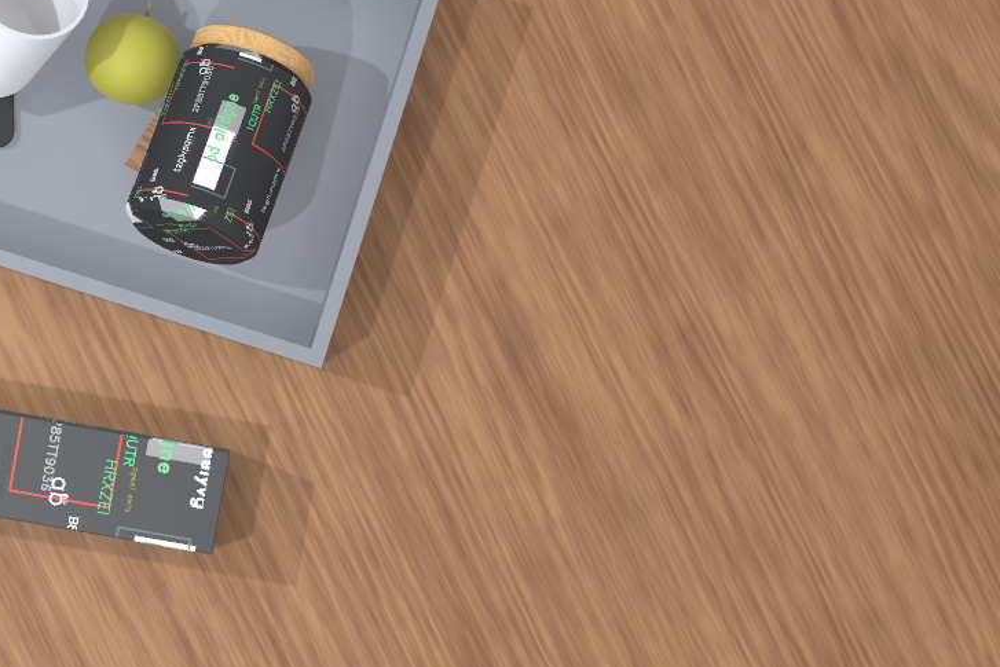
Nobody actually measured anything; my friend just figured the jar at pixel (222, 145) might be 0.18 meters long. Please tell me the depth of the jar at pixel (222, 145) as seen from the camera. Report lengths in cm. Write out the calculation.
Physical size ~ 15.3 cm
Edges: (182, 255), (263, 33)
Apparent size = sqrt((263 - 182)**2 + (255 - 33)**2) = 236 px
Focal length ~ 5450 px
Distance = focal length * physical size / apparent size = 5450 * 15.3 / 236 = 353.3 cm
